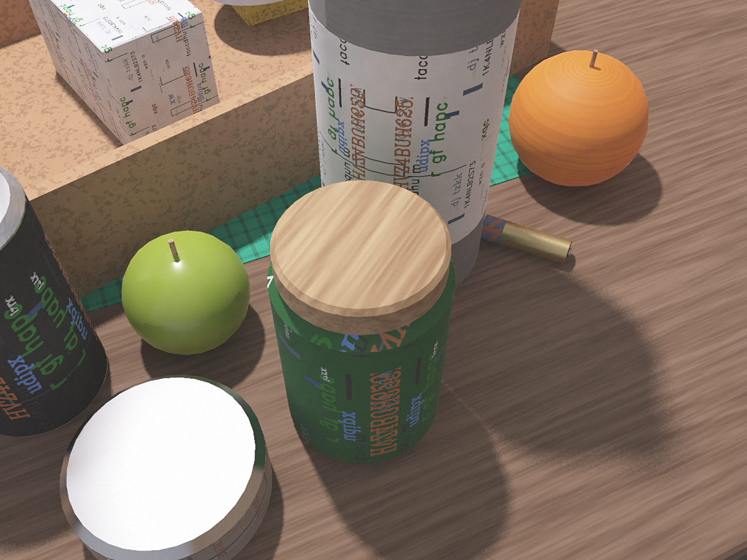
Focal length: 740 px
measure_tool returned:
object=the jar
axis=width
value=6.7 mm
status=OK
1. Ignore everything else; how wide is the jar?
About 6.7 centimeters, going by the photo. Is 6.7 mm a typo?
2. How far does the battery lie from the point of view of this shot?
41.6 centimeters
